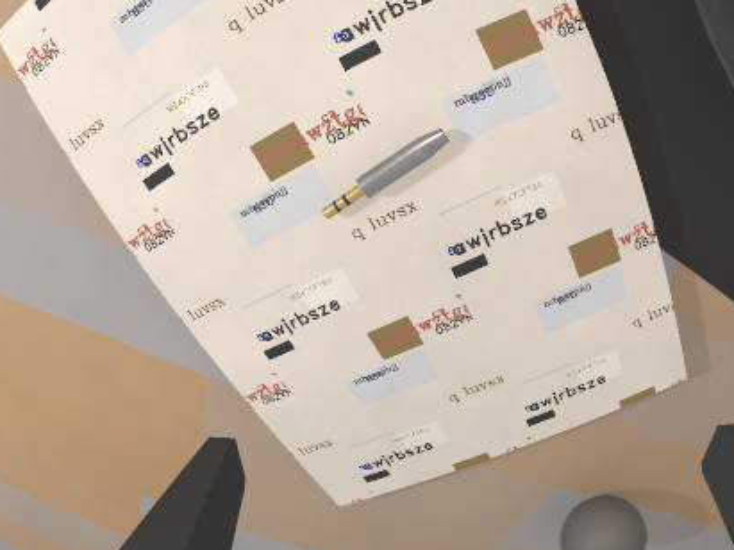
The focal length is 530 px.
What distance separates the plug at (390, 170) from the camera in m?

0.145 meters

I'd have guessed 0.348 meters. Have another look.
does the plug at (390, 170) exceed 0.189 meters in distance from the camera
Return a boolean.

false

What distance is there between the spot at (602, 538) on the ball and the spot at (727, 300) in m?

0.115 meters

